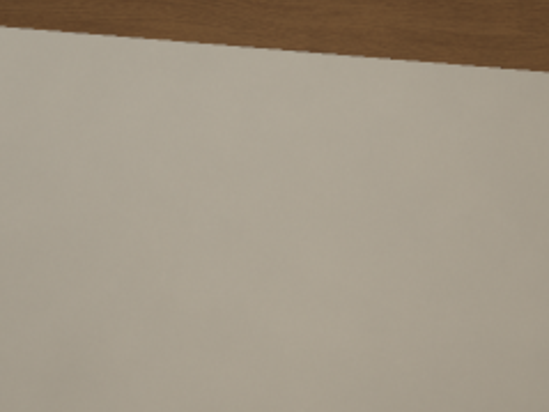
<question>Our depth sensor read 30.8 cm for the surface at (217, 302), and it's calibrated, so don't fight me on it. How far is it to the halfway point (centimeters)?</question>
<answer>15.4 cm.</answer>
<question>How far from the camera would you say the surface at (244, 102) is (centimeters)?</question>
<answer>33.7 cm.</answer>
